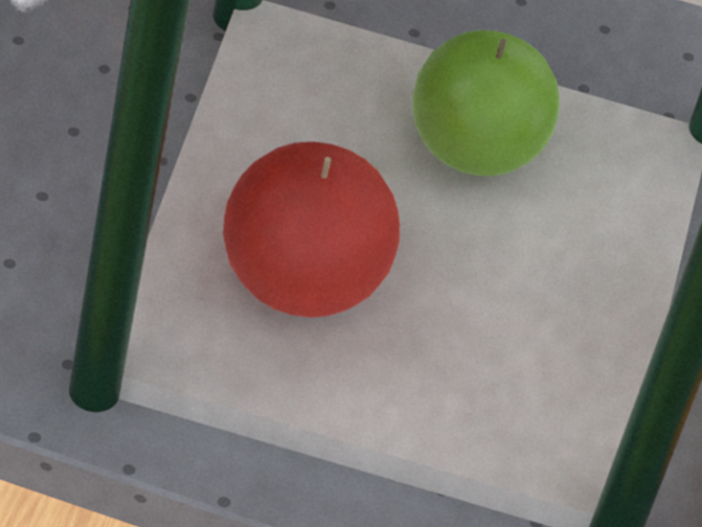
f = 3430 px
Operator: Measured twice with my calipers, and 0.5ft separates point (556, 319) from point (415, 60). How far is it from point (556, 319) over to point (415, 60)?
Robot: 0.5ft
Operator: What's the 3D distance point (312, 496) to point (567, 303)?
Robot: 0.5ft
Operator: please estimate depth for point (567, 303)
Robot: 4.8ft
